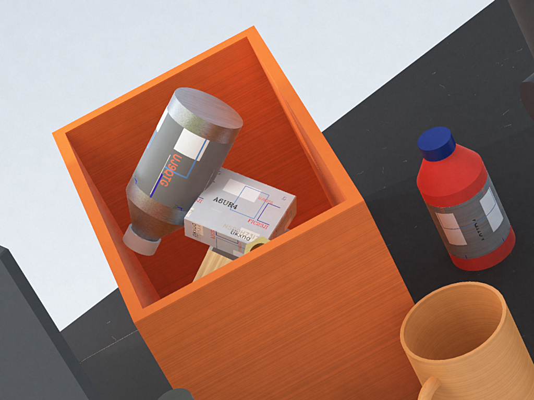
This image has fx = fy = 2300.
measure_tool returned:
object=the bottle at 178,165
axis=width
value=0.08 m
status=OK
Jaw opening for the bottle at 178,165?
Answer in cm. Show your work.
Physical size = 8.0 cm (given)
There's nothing to calculate: the width is 8.0 cm.
